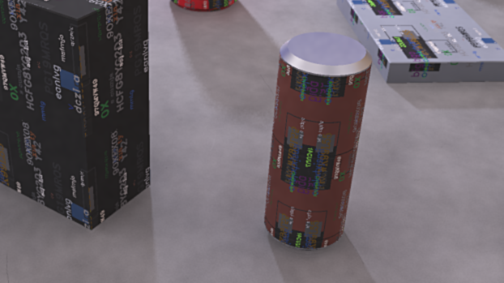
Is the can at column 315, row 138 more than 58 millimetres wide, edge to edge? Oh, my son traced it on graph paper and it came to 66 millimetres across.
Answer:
yes
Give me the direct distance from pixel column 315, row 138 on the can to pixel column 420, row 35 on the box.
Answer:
443 millimetres
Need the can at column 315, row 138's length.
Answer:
180 millimetres
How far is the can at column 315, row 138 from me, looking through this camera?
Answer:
540 millimetres
